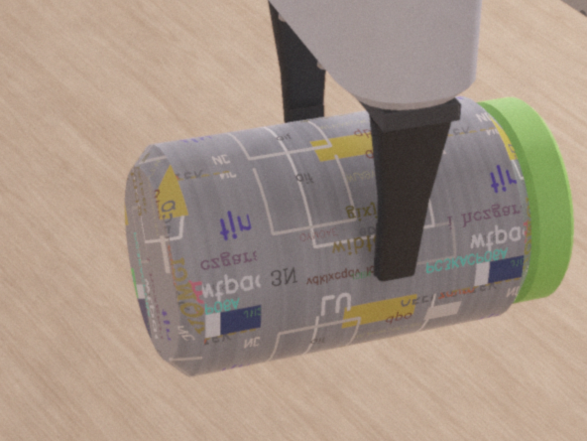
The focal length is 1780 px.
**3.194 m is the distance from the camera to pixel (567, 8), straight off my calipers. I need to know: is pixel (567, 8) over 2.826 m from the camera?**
yes

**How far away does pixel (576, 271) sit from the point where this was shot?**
approx. 2.667 m

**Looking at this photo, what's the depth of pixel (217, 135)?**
approx. 0.712 m

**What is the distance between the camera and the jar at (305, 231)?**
approx. 0.682 m

